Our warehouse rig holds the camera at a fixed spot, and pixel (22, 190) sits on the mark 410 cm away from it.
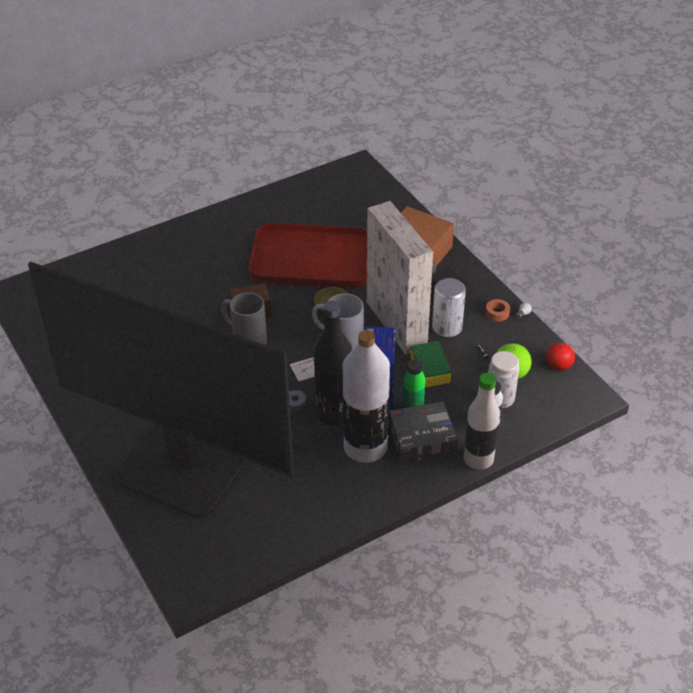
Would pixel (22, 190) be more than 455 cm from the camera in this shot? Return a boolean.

False

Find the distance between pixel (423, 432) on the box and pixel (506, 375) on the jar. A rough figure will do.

21 cm.

